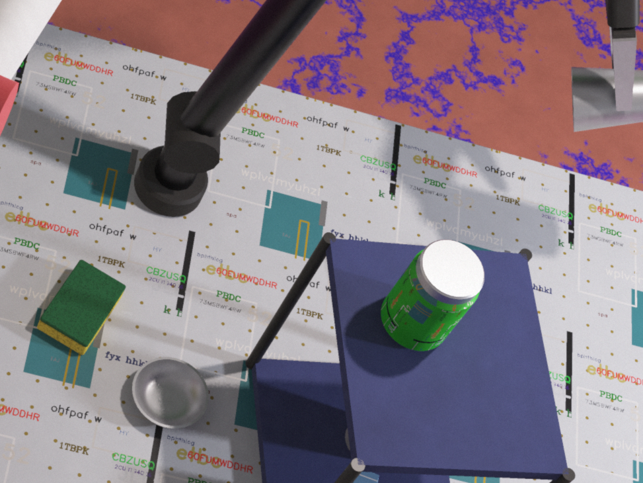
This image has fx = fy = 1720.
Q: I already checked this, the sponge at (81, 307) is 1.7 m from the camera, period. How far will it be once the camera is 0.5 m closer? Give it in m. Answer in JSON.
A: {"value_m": 1.2}
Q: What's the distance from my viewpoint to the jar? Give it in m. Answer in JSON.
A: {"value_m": 1.43}
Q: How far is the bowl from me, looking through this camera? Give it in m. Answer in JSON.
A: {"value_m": 1.7}
